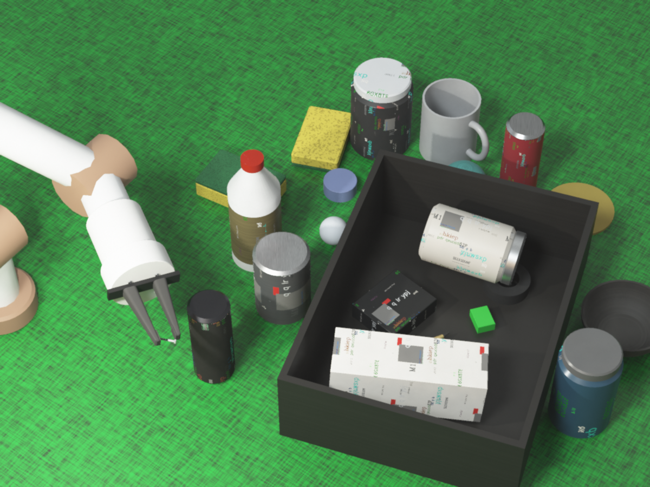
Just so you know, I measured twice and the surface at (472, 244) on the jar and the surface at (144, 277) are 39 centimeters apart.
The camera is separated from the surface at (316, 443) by 163 centimeters.
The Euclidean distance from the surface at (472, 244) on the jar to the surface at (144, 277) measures 39 centimeters.
